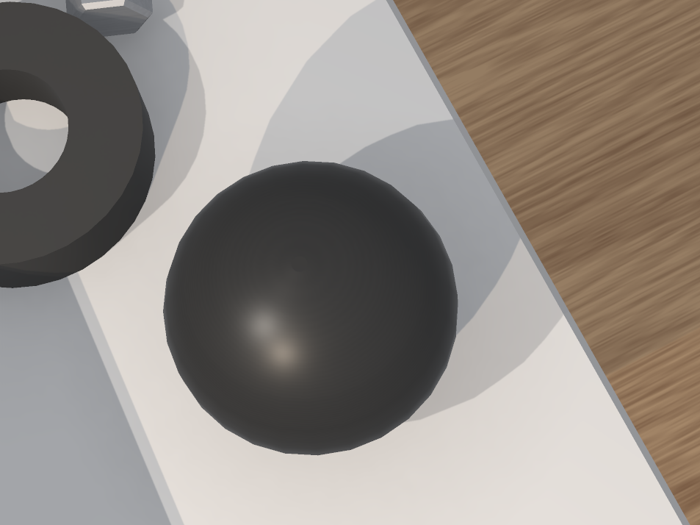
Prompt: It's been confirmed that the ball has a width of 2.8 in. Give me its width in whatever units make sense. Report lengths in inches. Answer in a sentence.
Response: The ball measures 2.8 in across.

